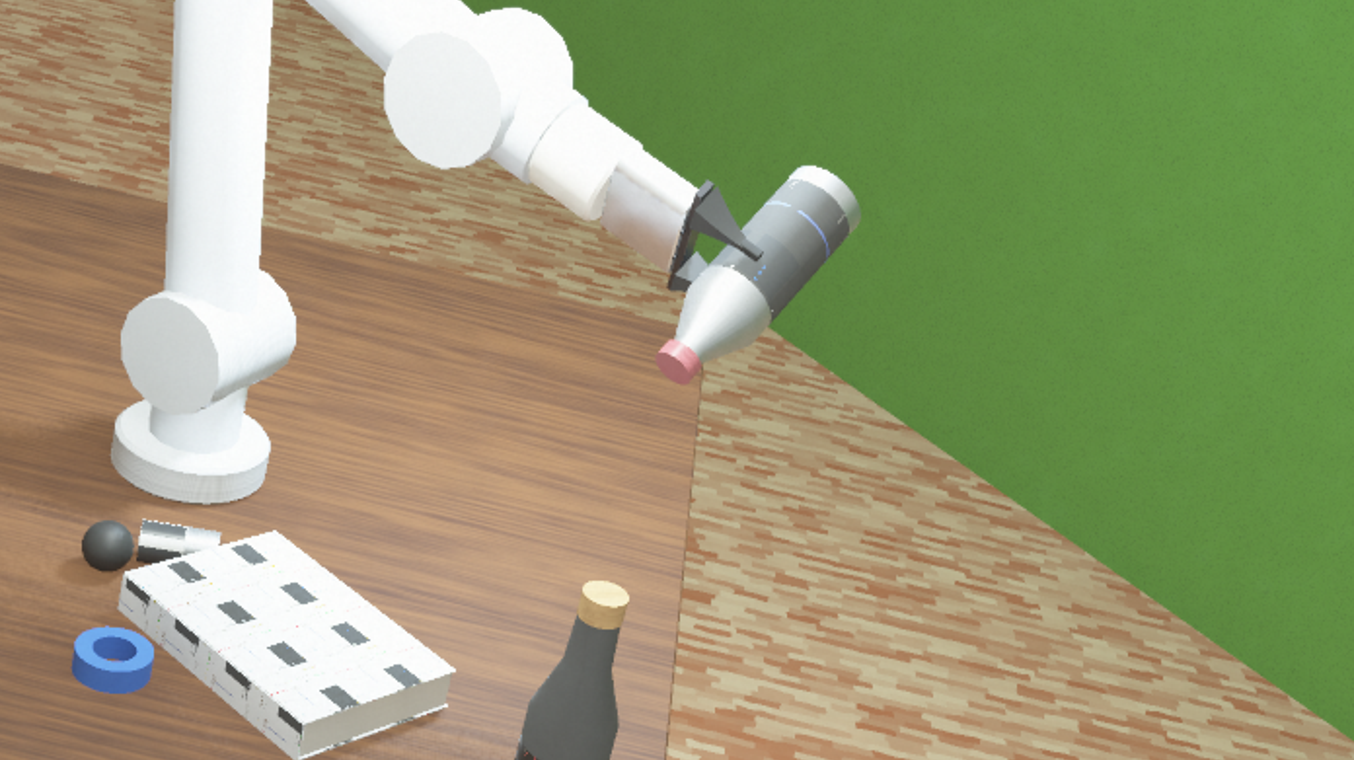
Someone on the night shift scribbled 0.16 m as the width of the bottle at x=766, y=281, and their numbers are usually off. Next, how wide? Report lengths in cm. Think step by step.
Distance ≈ 168.4 cm
Edges: (724, 251), (784, 306)
Apparent size = √((784 - 724)² + (306 - 251)²) = 81 px
Focal length ≈ 2420 px
Real size = distance × apparent size / focal length = 168.4 × 81 / 2420 = 5.6 cm
